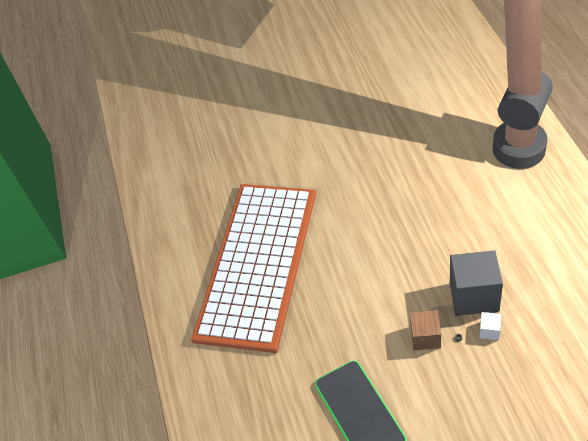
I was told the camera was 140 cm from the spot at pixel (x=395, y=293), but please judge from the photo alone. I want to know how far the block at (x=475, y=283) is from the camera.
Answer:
Roughly 111.6 cm from the viewpoint.
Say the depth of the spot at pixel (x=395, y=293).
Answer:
The spot at pixel (x=395, y=293) sits about 121.1 cm away.
